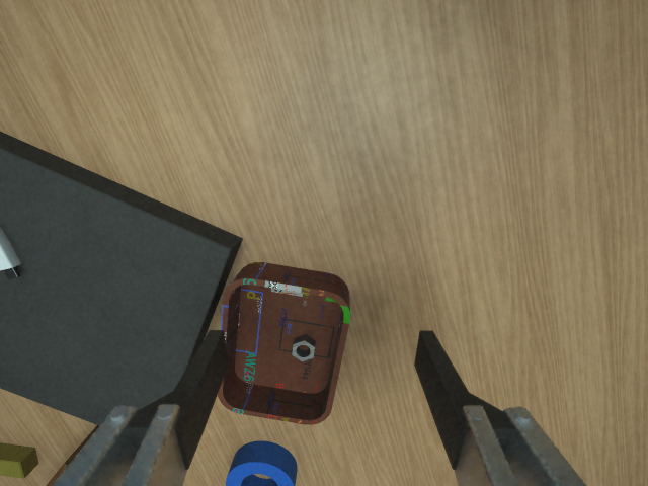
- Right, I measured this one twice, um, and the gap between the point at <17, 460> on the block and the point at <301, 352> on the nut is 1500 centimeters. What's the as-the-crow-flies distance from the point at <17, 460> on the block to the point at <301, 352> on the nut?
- Roughly 28.2 centimeters. The 1500 centimeters figure must have the wrong number or unit.
